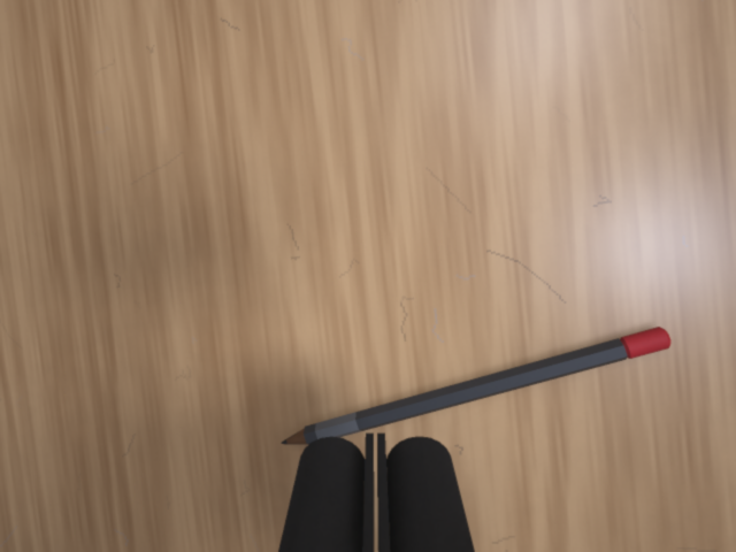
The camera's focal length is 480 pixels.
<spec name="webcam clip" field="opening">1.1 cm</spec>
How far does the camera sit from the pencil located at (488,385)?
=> 15.6 cm.
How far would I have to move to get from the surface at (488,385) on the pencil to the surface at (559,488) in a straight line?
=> 4.3 cm.
